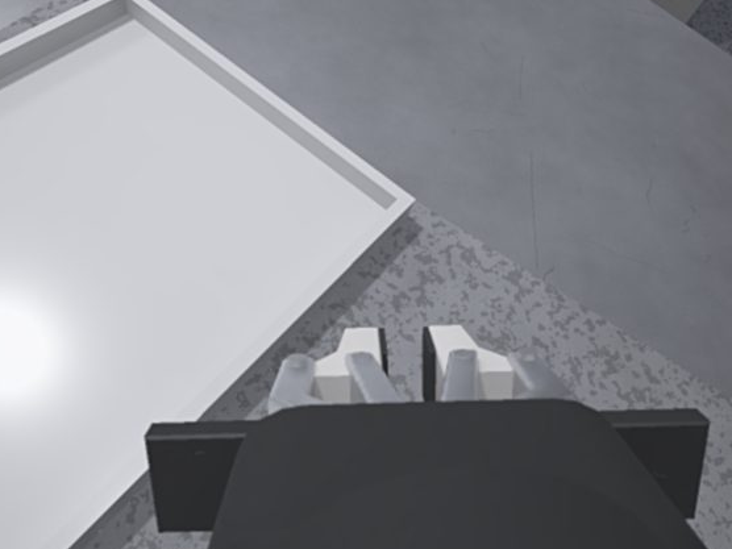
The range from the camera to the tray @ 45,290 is 21.9 centimetres.
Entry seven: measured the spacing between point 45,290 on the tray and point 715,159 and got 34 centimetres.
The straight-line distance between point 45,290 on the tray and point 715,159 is 34 centimetres.
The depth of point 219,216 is 24.9 centimetres.
